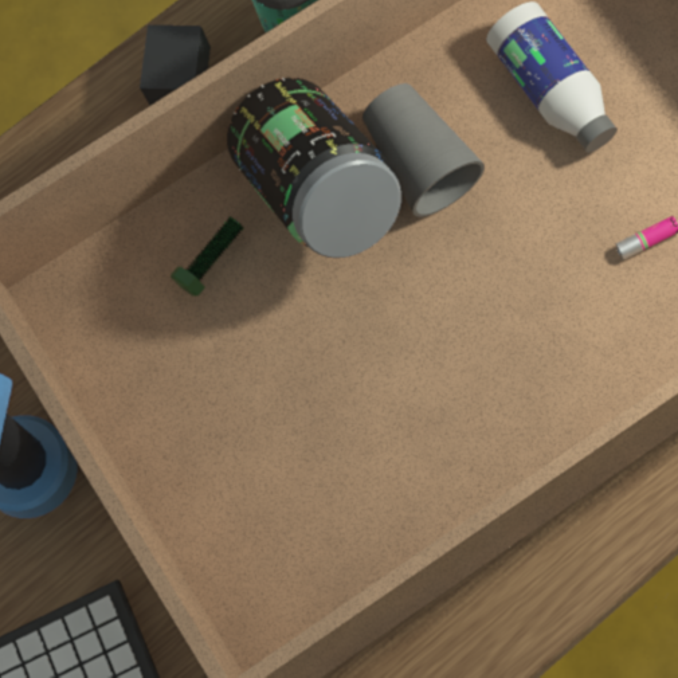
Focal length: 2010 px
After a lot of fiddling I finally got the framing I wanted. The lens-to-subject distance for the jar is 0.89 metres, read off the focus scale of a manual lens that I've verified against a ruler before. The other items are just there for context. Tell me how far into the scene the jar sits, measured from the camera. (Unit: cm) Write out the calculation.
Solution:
Depth ≈ 89.0 cm (given)
So the depth is 89.0 cm.
